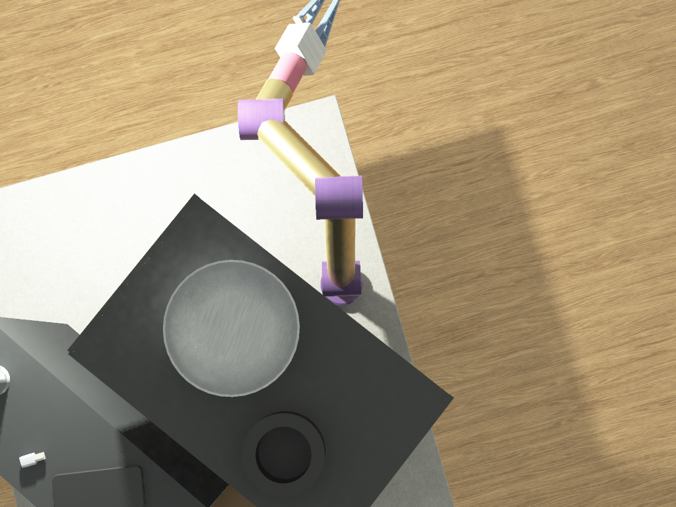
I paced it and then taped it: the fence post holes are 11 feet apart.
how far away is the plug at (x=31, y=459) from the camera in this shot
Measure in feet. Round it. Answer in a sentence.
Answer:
The camera is separated from the plug at (x=31, y=459) by 5 feet.
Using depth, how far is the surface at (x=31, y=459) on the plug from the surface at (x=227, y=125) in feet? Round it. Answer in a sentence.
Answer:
The 3D distance between the surface at (x=31, y=459) on the plug and the surface at (x=227, y=125) comes to 3 feet.
